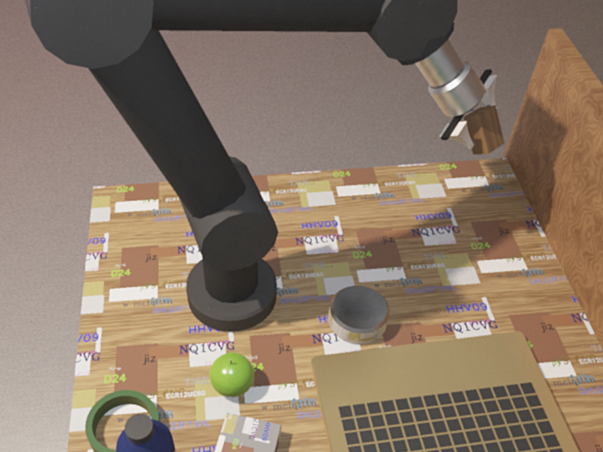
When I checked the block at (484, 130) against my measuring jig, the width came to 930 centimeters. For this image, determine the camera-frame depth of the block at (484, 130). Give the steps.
930 centimeters can't be right, so I'll go by the picture.
True size ≈ 4.4 cm
Opposite edges: (469, 134), (500, 126)
Apparent size = √((500 - 469)² + (134 - 126)²) = 32 px
Focal length ≈ 660 px
Distance from the camera = focal length × true size / apparent size = 660 × 4.4 / 32 = 90.8 cm
